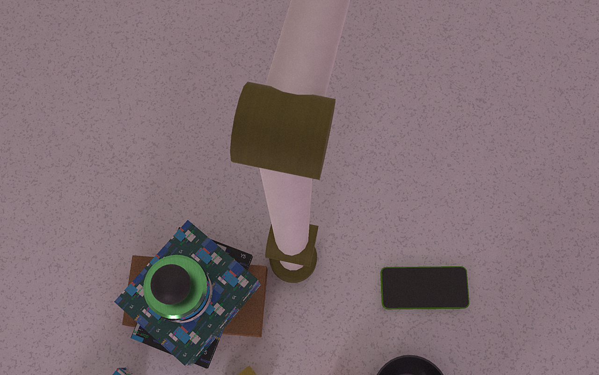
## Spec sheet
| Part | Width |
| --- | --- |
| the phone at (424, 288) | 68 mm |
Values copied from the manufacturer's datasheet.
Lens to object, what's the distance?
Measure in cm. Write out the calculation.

True size ≈ 6.8 cm (your figure)
Opposite edges: (424, 267), (425, 308)
Size in the image = sqrt((425 - 424)^2 + (308 - 267)^2) = 41 px
Focal length ≈ 640 px
Depth = focal length * true size / size in the image = 640 * 6.8 / 41 = 106.1 cm
